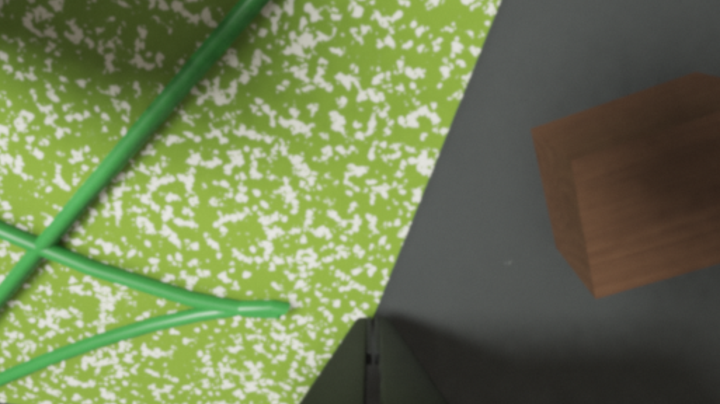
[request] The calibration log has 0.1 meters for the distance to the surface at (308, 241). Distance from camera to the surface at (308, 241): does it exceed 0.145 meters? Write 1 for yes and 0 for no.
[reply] 0
